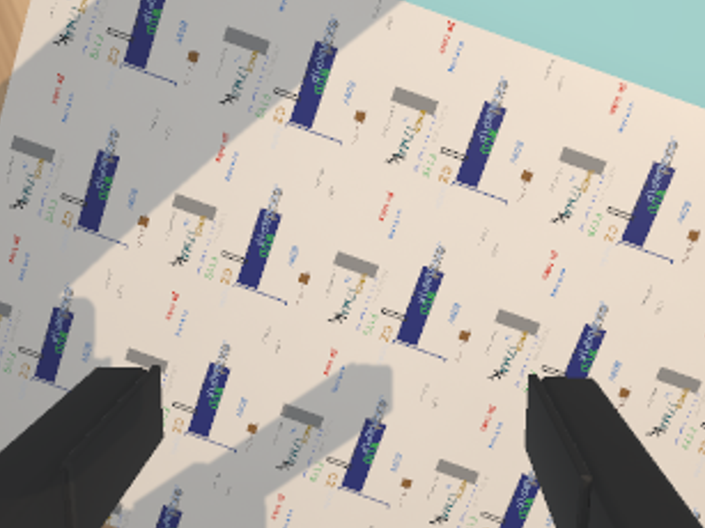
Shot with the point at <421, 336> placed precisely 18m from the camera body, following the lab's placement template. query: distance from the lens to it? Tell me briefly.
I think there's been a mix-up: it looks like 0.2m, not 18m.
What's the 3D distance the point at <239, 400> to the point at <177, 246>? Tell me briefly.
approx 0.059m
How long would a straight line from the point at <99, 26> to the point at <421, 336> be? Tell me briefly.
About 0.148m.
